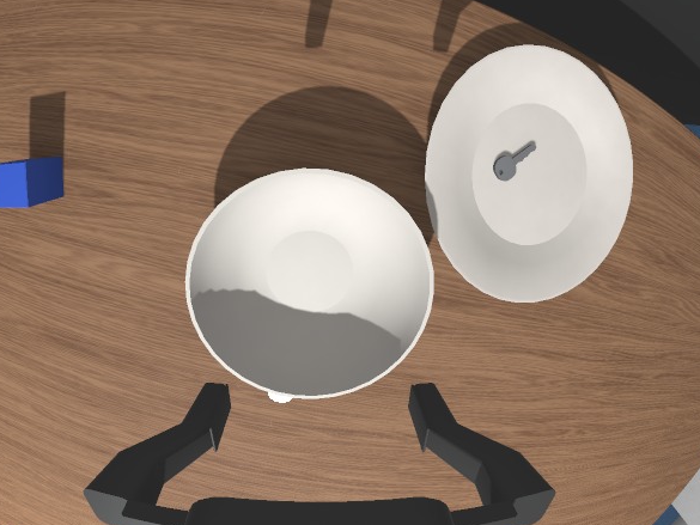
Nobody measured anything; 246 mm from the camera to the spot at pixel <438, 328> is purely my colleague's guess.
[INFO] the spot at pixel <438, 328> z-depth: 316 mm.
